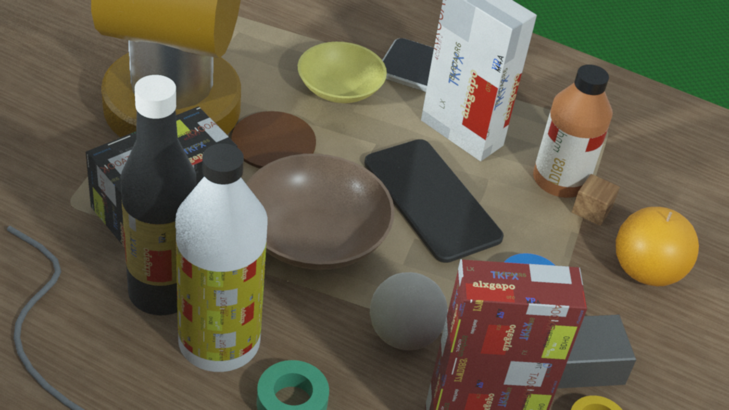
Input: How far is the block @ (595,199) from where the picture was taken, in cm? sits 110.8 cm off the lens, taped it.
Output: 110.8 cm
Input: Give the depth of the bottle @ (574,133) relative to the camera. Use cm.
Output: approx. 109.1 cm
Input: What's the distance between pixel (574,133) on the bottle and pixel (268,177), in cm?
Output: approx. 29.4 cm
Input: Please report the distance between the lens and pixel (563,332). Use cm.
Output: approx. 82.2 cm
